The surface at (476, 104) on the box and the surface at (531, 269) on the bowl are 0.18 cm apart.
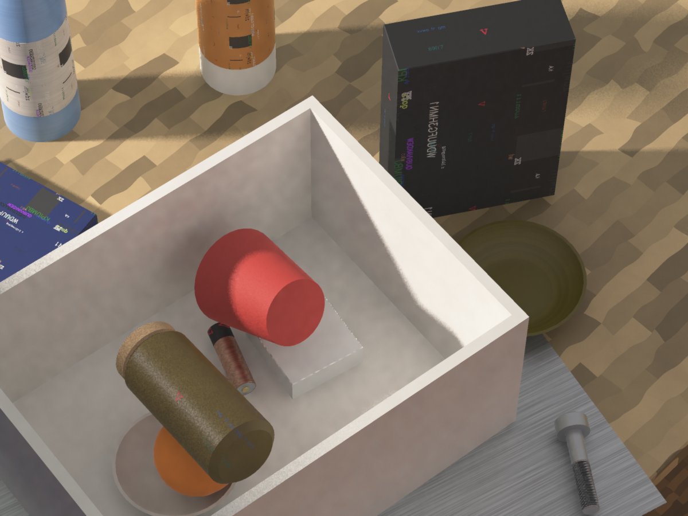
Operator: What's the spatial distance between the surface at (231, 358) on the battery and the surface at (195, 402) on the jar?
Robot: Approx. 0.18 m
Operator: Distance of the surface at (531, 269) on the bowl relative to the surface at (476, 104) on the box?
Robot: Roughly 0.18 m. The 0.18 cm figure must have the wrong number or unit.
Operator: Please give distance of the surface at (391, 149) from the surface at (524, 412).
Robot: Approx. 0.27 m
